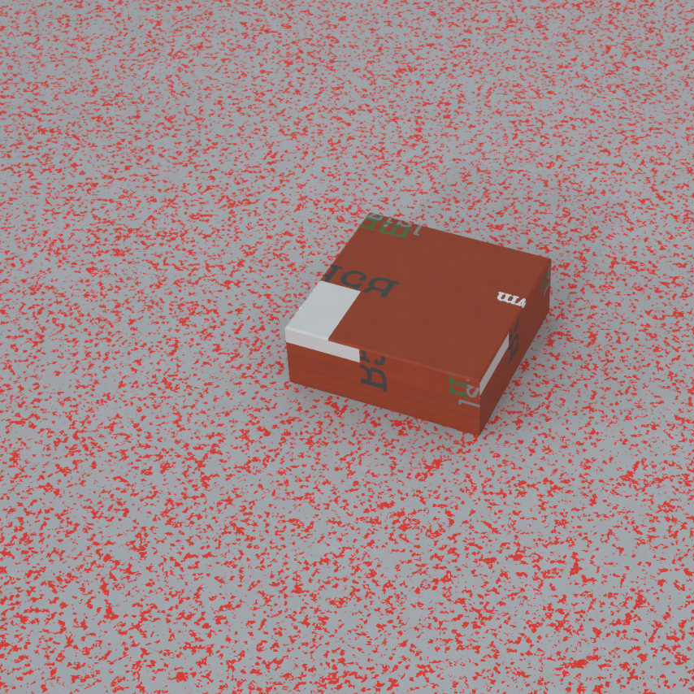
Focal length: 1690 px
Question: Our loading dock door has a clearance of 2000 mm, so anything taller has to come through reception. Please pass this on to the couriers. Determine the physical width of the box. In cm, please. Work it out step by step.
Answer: Distance from the camera ≈ 65.0 cm
Edges: (312, 289), (527, 350)
Apparent size = √((527 - 312)² + (350 - 289)²) = 223 px
Physical size = distance from the camera × apparent size / focal length = 65.0 × 223 / 1690 = 8.6 cm
